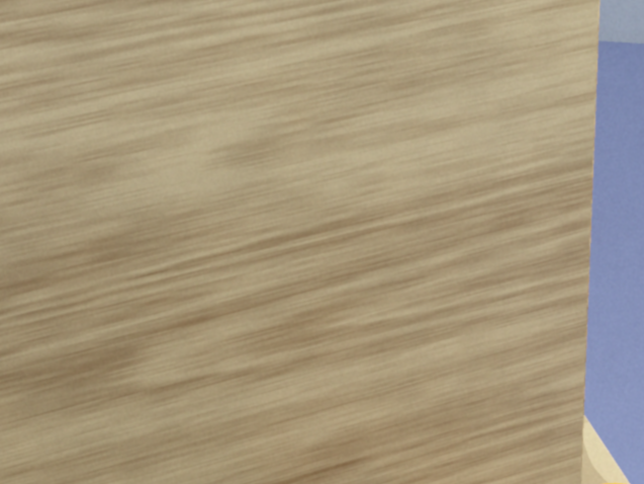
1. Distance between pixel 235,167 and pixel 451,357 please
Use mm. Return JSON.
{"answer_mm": 171}
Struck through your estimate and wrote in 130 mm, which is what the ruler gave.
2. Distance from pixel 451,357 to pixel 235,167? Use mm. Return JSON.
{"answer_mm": 130}
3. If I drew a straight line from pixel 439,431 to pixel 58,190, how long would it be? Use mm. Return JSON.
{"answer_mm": 196}
